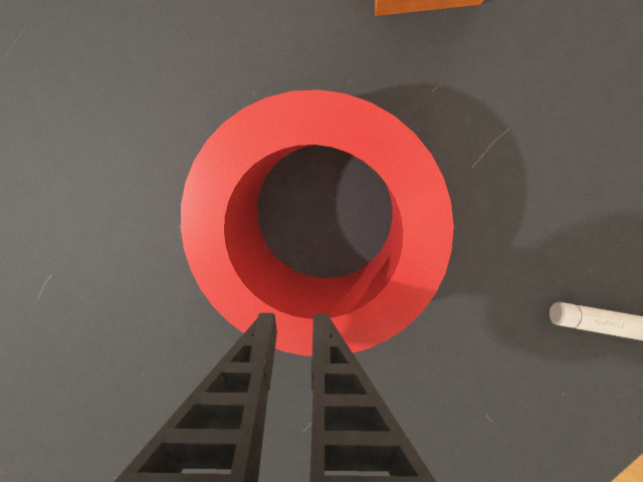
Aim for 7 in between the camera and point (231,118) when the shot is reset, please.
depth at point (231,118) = 5 in
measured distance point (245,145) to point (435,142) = 4 in
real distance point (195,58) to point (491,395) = 10 in
